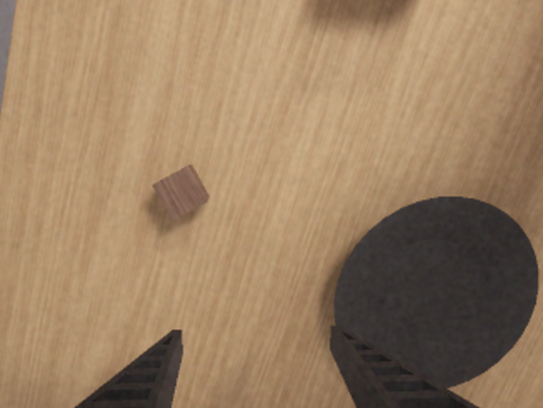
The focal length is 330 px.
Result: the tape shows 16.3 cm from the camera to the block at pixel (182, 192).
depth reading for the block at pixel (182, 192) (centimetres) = 16.3
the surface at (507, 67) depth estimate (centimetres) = 19.8
